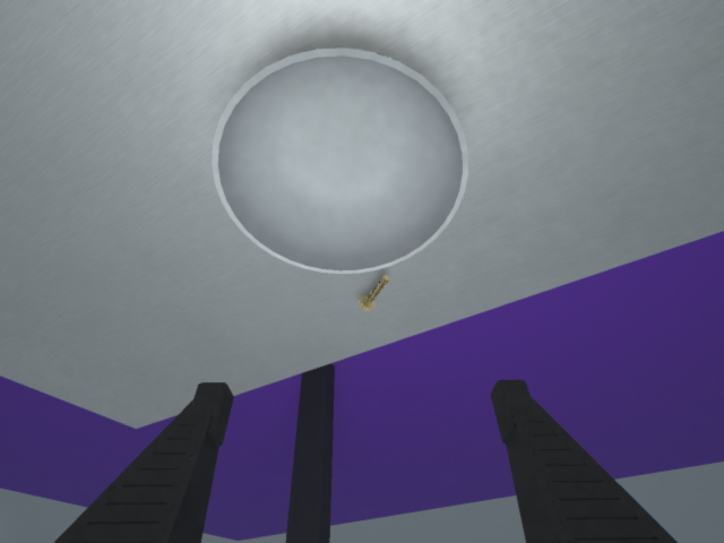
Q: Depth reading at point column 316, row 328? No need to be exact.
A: 37 centimetres
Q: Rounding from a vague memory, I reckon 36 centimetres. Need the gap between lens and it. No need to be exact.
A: 37 centimetres
